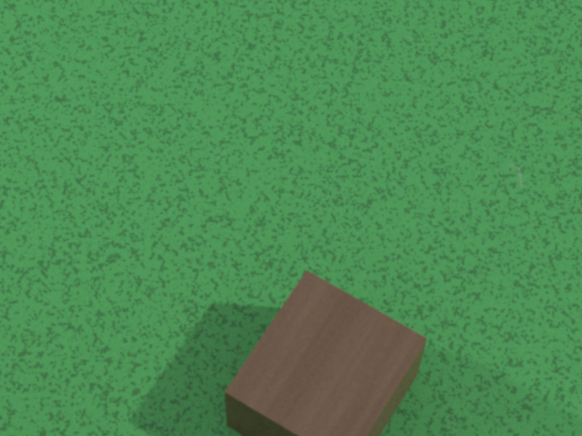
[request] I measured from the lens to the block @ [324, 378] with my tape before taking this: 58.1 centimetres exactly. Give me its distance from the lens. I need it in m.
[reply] 0.581 m.
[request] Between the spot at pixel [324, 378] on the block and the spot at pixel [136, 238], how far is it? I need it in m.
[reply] 0.114 m.
